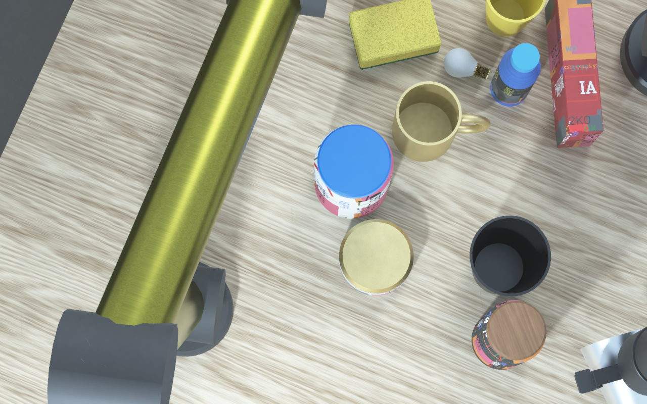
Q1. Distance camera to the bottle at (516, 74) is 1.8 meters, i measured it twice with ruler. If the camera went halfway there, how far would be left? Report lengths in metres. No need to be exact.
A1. 0.9 meters

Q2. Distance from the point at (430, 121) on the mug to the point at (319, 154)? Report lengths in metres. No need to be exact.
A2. 0.2 meters

